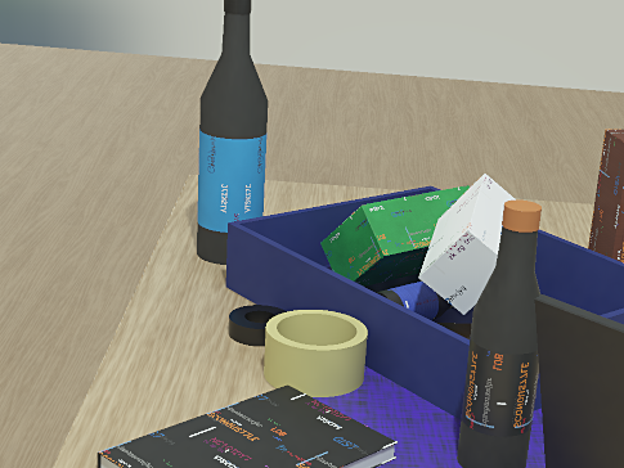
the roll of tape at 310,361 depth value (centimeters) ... 119.2
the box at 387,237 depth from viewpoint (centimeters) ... 139.2
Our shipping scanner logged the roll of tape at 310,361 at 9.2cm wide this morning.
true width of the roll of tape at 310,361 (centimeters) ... 9.2
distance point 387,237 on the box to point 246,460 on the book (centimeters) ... 40.7
